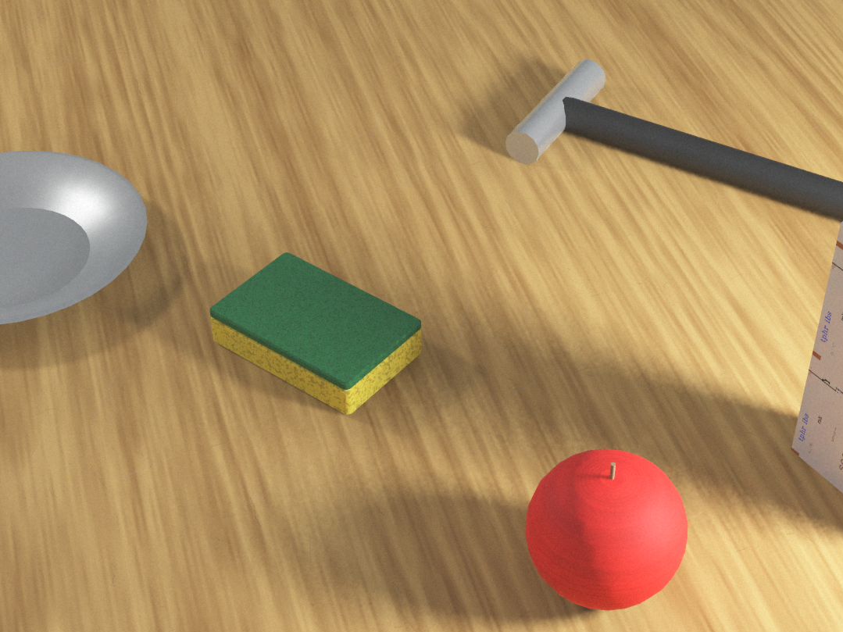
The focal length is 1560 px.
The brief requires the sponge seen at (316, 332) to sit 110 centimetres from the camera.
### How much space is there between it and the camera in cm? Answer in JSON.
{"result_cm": 94}

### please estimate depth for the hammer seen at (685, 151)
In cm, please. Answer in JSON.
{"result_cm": 109.6}

